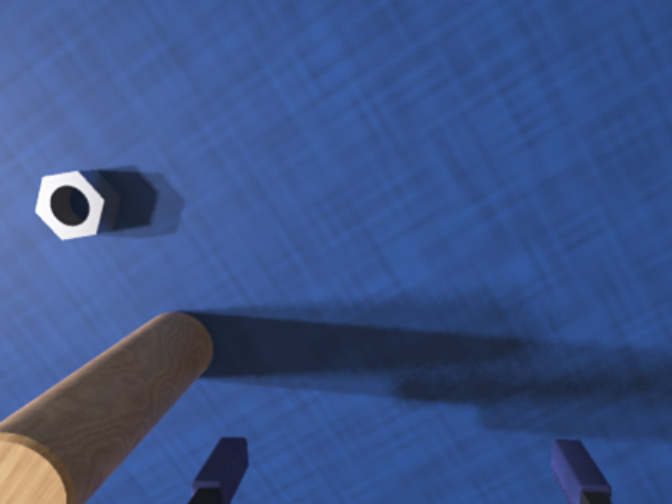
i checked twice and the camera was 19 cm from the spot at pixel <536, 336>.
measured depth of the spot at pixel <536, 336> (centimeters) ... 19
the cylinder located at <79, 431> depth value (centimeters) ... 12.7
